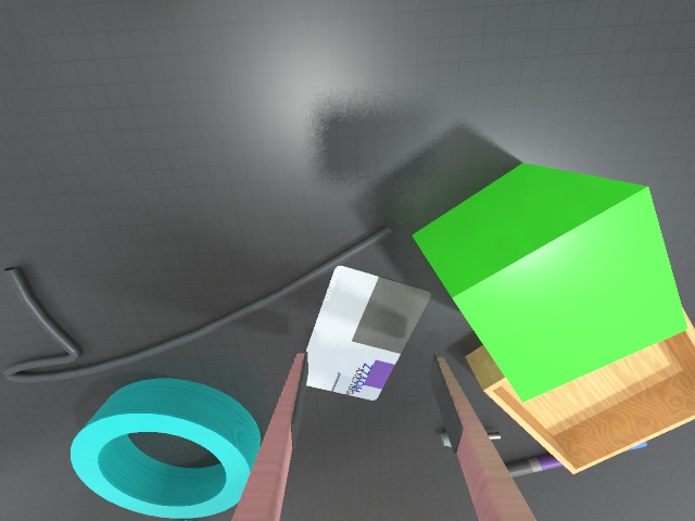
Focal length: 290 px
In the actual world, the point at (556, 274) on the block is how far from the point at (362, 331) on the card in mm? Approximately 102mm.
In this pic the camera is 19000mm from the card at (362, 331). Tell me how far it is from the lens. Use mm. About 164mm, going by the photo. Is 19000mm a typo?
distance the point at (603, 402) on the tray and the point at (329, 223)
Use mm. Roughly 213mm.
